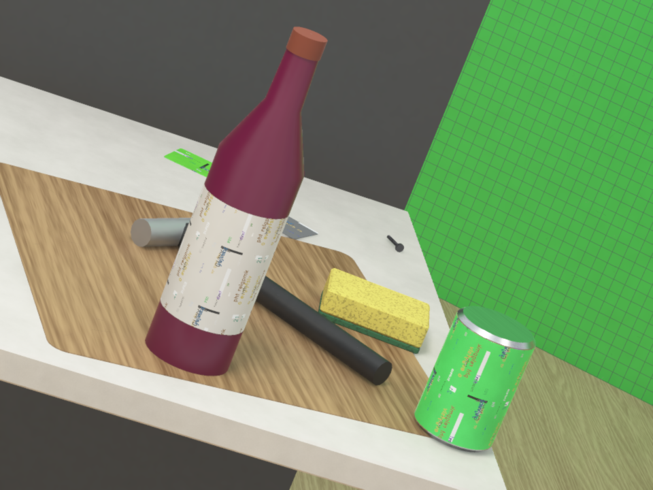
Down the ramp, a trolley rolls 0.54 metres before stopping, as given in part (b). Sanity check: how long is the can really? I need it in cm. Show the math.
Depth ≈ 201.8 cm
Edge pixels: (446, 445), (502, 314)
Apparent span = √((502 - 446)² + (445 - 314)²) = 142 px
Focal length ≈ 2310 px
Real span = depth × apparent span / focal length = 201.8 × 142 / 2310 = 12.4 cm
